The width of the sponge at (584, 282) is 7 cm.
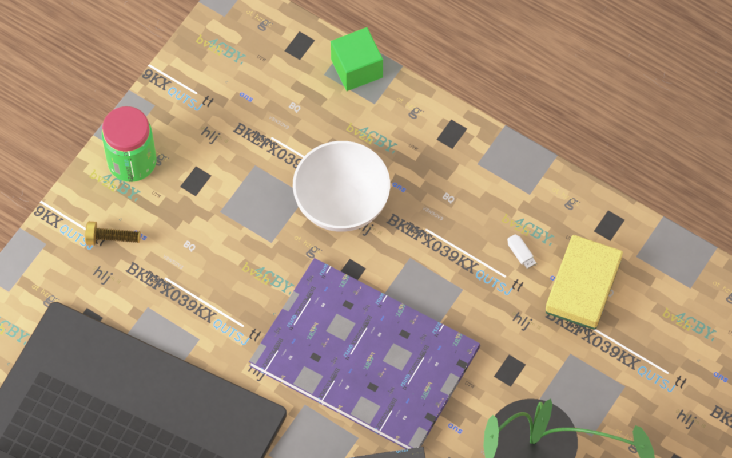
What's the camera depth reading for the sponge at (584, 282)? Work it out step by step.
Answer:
True size = 7.0 cm (from the question)
Edges: (558, 272), (609, 291)
Size in pixels = sqrt((609 - 558)^2 + (291 - 272)^2) = 54 px
Focal length: about 2620 px
Depth = focal length * true size / size in pixels = 2620 * 7.0 / 54 = 339.6 cm
